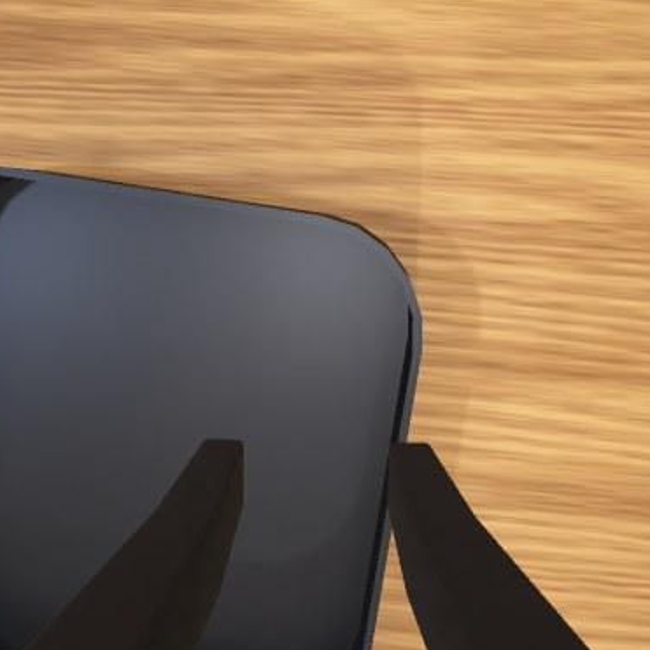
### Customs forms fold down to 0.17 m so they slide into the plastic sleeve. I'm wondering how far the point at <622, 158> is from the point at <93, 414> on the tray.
0.164 m

